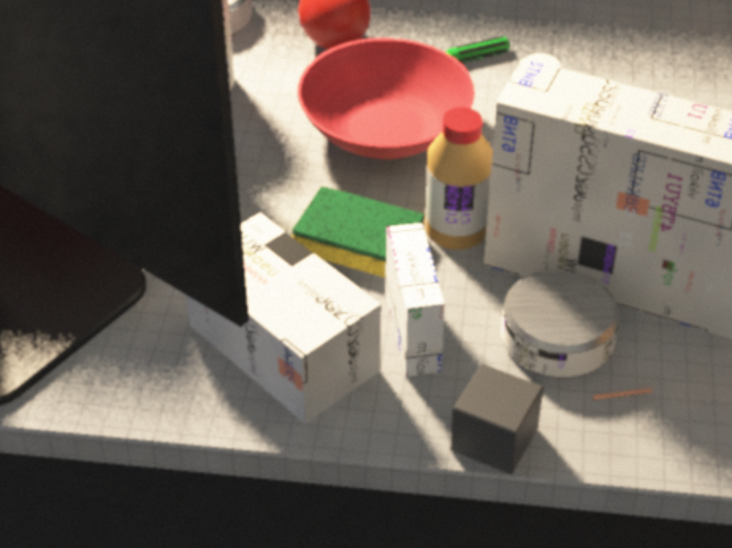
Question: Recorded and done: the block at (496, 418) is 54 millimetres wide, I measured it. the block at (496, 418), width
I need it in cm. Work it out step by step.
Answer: True size = 5.4 cm, as given
So the width is 5.4 cm.
